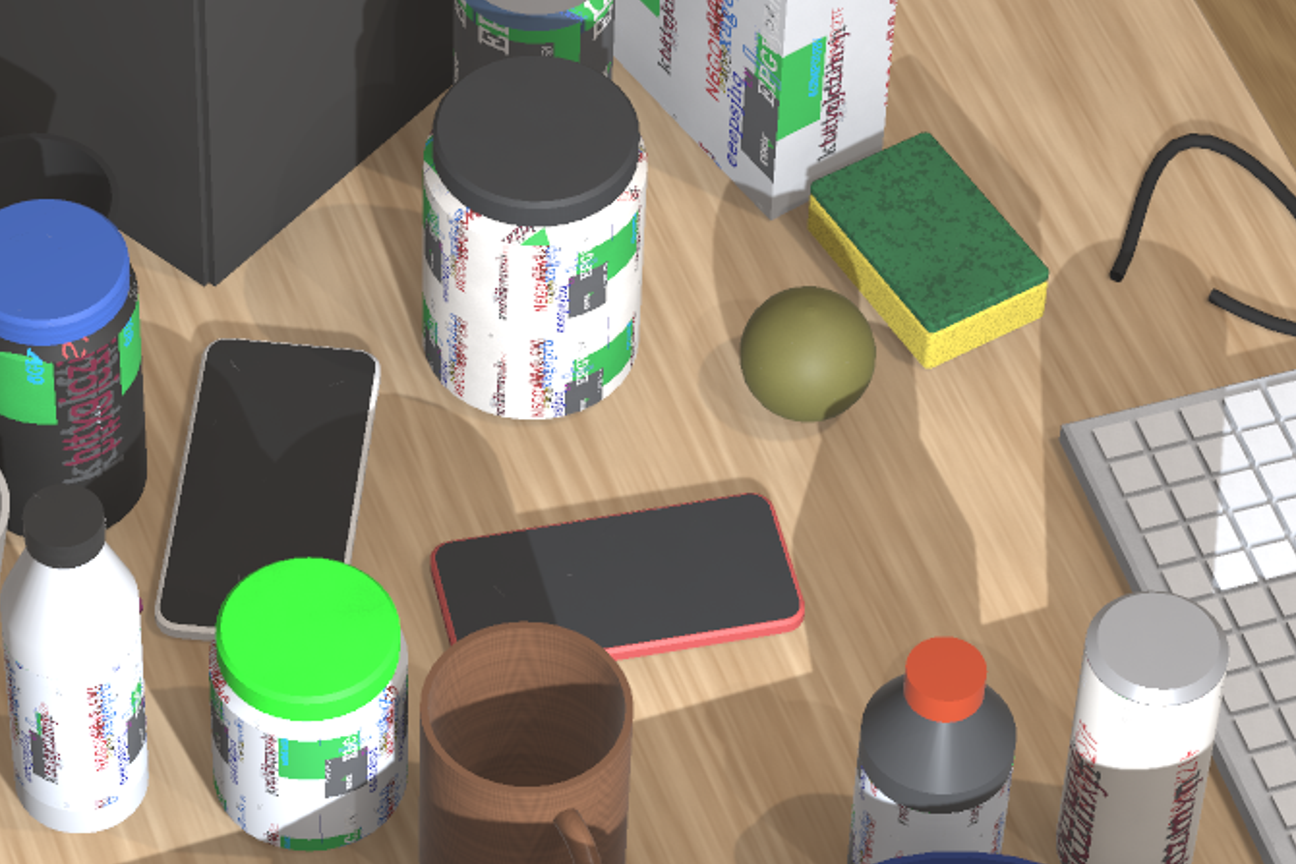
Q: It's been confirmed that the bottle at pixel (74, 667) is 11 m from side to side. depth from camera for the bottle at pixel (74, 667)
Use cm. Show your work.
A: 11 m can't be right, so I'll go by the picture.
True size ≈ 5.1 cm
Endpoints: (4, 663), (141, 653)
Size in pixels = sqrt((141 - 4)^2 + (663 - 653)^2) = 137 px
Focal length ≈ 5770 px
Distance = focal length * true size / size in pixels = 5770 * 5.1 / 137 = 214.8 cm
